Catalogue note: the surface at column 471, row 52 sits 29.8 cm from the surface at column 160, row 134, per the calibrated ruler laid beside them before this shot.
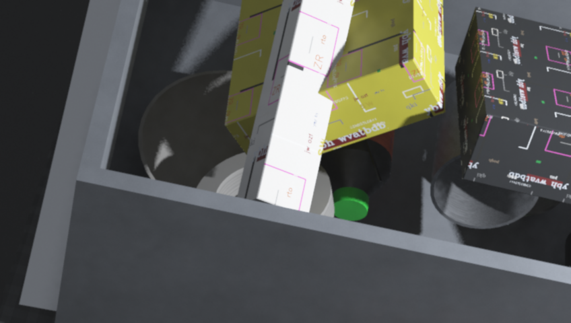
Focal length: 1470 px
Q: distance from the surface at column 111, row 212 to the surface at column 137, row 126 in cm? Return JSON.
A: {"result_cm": 30.7}
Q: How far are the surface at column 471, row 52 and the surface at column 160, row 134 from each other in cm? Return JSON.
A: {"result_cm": 29.8}
